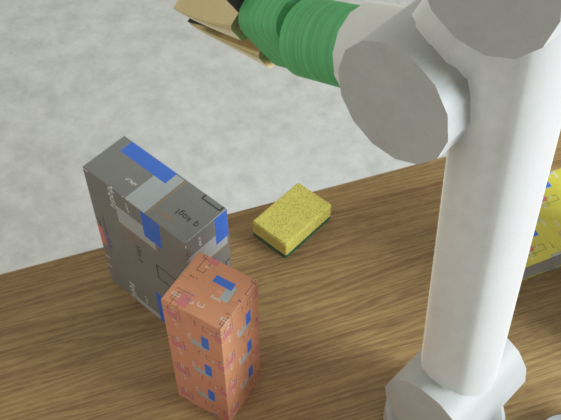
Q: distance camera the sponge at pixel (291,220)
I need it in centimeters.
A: 110.2
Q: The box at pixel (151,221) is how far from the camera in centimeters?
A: 87.6
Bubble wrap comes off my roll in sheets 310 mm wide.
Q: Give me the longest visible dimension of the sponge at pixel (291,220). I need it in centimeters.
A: 9.4
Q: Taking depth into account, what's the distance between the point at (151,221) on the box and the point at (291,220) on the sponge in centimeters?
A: 27
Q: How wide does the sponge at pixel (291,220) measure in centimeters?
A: 6.3
